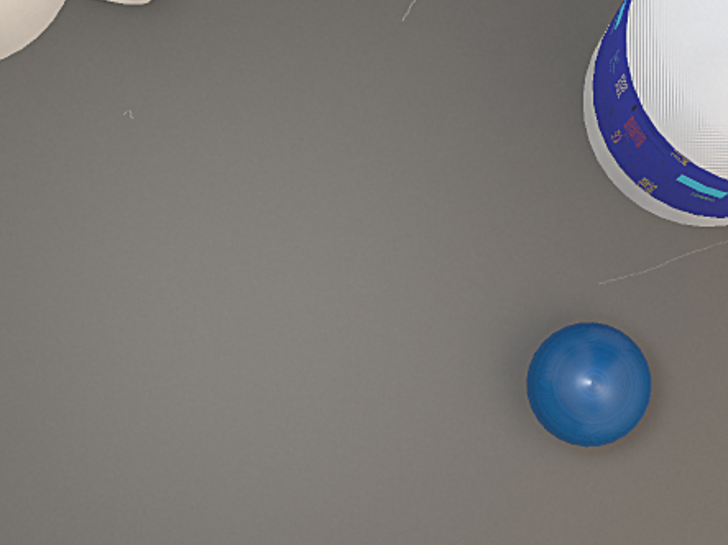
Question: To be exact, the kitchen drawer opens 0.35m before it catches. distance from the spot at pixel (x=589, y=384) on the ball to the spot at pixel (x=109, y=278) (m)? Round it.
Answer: approximately 0.17m

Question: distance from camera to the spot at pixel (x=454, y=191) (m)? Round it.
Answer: approximately 0.94m

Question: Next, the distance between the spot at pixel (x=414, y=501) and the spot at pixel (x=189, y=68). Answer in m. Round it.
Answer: approximately 0.17m

